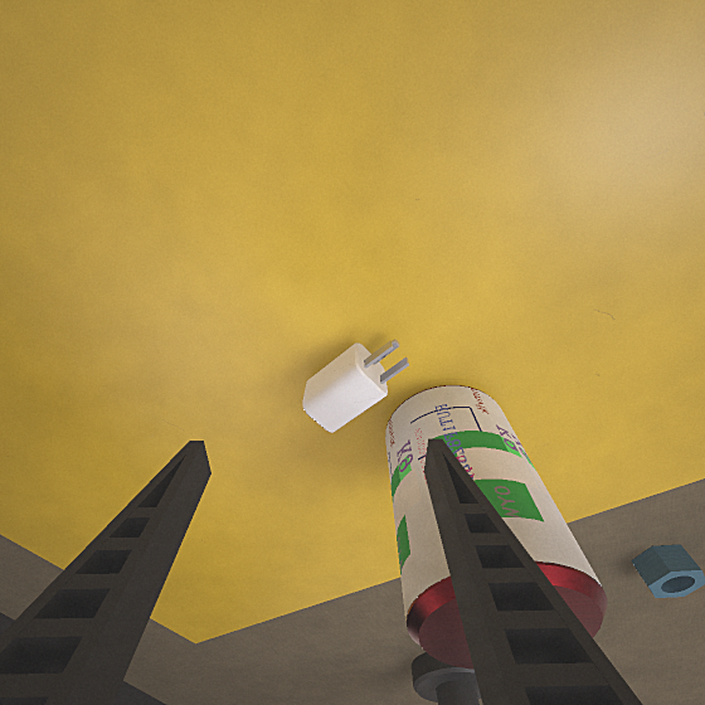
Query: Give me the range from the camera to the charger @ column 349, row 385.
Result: approximately 17.4 centimeters
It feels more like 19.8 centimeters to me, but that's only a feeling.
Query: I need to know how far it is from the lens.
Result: approximately 17.4 centimeters
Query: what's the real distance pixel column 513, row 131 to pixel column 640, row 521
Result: approximately 29.8 centimeters
